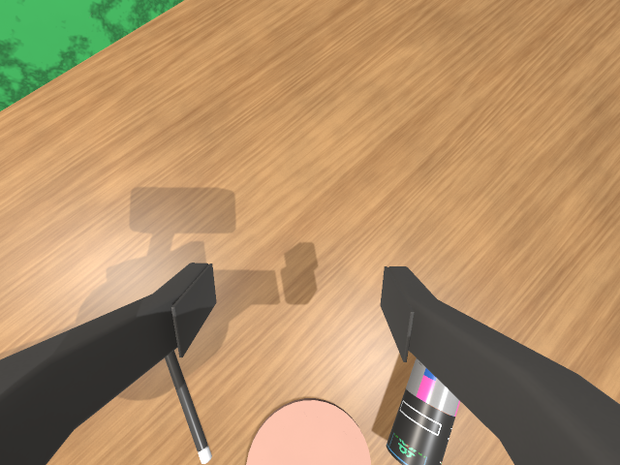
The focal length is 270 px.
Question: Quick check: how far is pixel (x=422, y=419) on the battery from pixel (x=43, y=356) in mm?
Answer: 194 millimeters

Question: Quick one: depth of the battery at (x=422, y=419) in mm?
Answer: 172 millimeters

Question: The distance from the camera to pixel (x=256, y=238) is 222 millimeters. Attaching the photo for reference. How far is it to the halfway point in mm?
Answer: 111 millimeters

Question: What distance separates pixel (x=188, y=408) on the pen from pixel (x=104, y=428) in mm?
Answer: 60 millimeters

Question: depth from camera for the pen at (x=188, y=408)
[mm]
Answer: 186 millimeters

